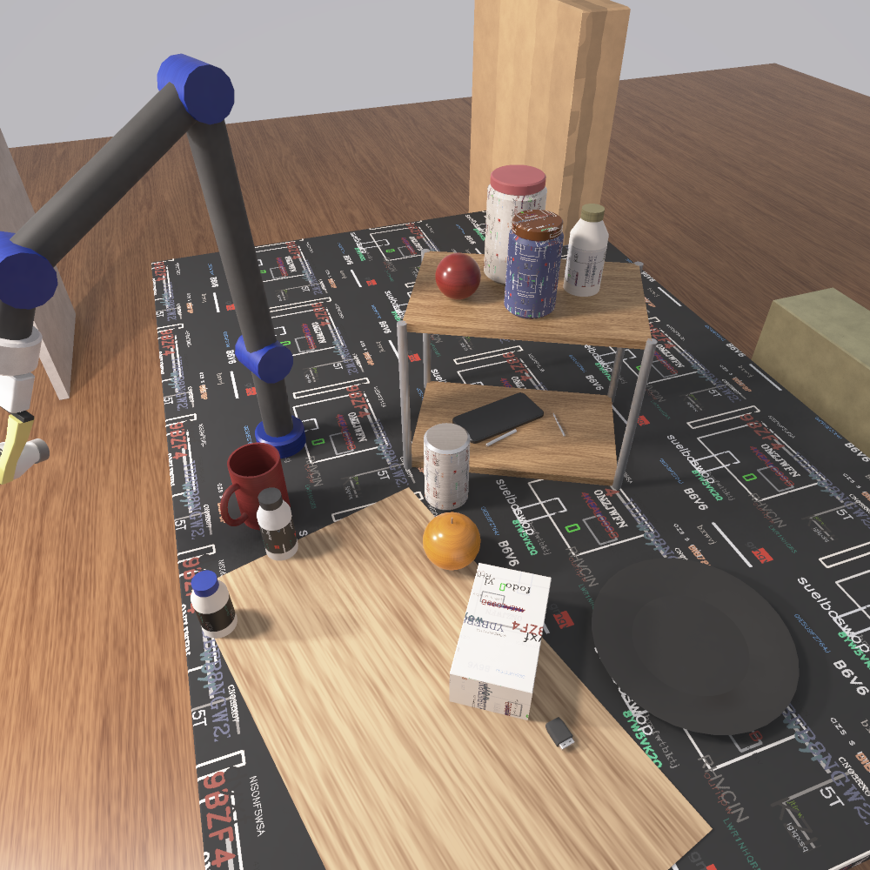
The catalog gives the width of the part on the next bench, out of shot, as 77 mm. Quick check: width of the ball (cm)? 6 centimetres
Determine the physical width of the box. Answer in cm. 9.2 centimetres
